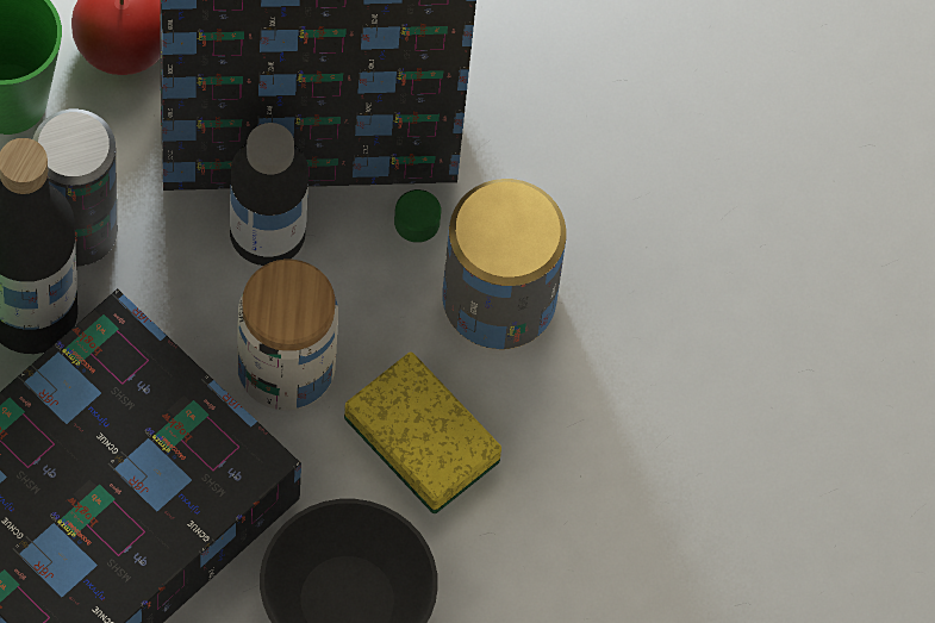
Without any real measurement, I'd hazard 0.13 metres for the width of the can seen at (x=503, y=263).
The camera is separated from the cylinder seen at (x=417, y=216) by 3.72 metres.
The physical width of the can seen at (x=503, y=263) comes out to 0.07 metres.
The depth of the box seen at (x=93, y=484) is 3.6 metres.
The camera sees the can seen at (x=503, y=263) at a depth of 3.61 metres.
